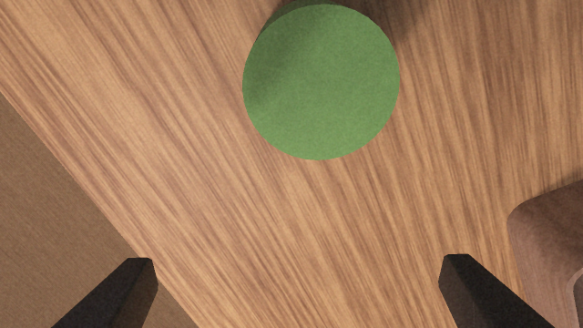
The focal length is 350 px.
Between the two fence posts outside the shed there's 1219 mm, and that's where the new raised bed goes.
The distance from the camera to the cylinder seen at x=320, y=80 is 132 mm.
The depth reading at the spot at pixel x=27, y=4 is 169 mm.
